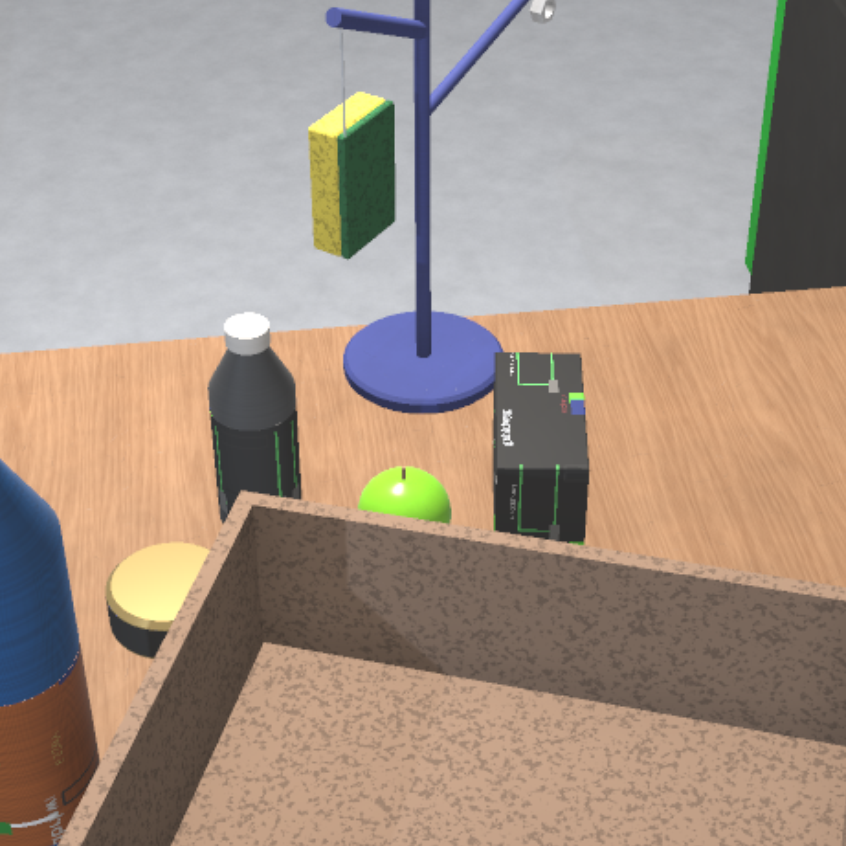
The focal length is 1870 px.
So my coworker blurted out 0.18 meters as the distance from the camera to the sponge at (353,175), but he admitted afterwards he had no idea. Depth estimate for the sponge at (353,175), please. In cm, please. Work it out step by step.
True size ≈ 10.6 cm
Edge pixels: (350, 98), (354, 254)
Size in pixels = √((354 - 350)² + (254 - 98)²) = 156 px
Depth = focal length × true size / size in pixels = 1870 × 10.6 / 156 = 127.1 cm
